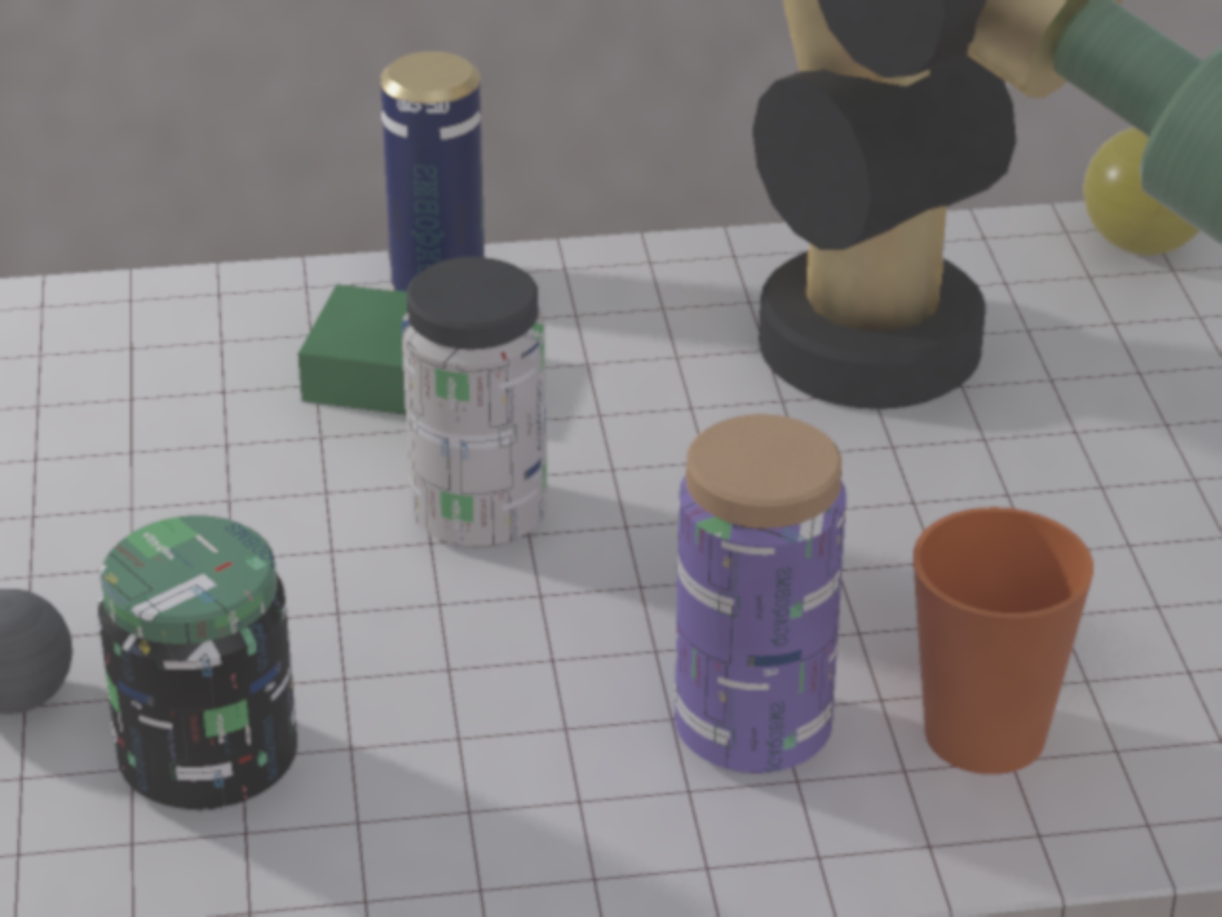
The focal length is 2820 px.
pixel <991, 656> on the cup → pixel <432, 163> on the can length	464 mm
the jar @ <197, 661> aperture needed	77 mm
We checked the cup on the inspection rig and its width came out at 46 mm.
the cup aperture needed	46 mm
